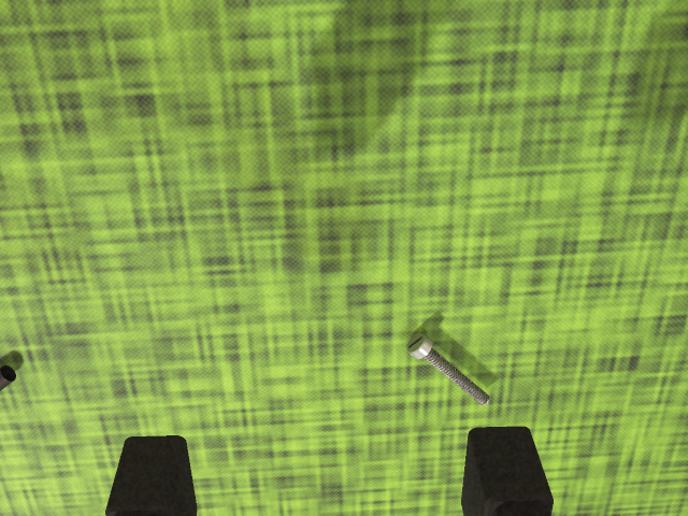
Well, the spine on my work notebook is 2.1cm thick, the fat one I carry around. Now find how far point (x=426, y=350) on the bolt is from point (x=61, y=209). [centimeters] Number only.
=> 8.3
